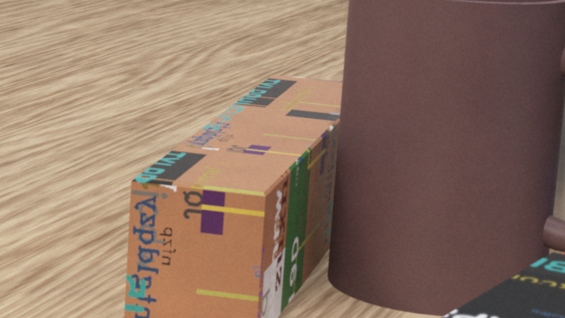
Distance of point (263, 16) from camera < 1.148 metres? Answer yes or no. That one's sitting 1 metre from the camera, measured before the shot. Yes
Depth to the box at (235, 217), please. 0.457 metres
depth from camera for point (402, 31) 0.49 metres
